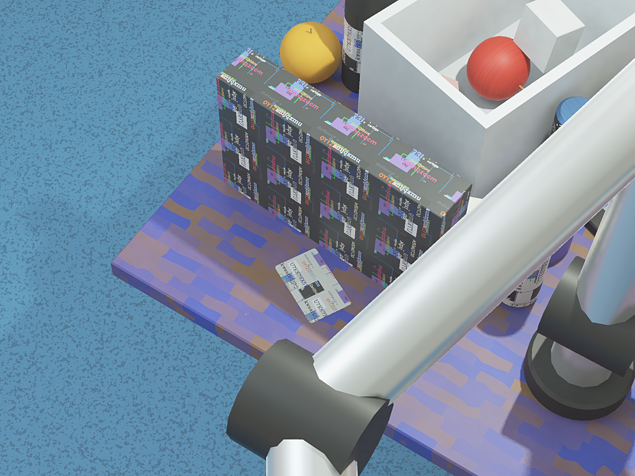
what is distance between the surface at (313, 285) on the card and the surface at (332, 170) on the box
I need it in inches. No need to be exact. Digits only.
7

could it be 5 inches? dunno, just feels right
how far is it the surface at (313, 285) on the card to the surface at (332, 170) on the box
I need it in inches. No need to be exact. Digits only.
7

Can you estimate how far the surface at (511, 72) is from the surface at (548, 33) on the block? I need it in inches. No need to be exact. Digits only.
3

